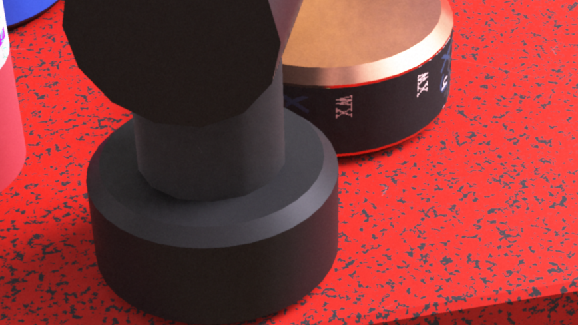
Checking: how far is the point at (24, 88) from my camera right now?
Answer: 49.2 centimeters
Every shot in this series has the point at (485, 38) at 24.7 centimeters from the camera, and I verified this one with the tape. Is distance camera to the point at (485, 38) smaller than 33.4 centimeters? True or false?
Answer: true
